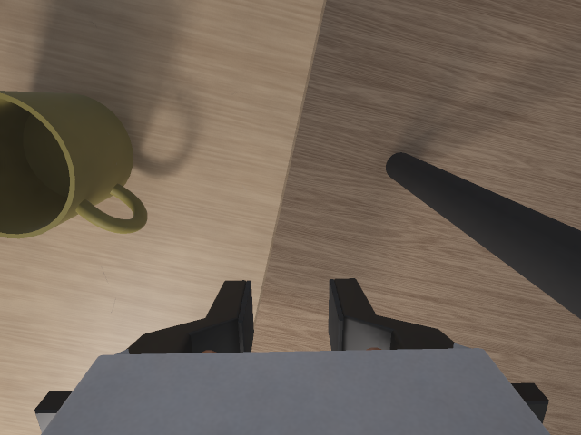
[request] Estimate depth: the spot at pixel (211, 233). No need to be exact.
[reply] Estimated at 31 centimetres.
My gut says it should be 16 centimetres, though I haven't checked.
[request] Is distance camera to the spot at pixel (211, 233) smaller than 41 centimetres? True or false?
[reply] True
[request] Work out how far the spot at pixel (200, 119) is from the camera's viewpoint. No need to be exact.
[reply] It's about 28 centimetres away.
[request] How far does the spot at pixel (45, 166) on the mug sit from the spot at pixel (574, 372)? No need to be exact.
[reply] Just about 186 centimetres.
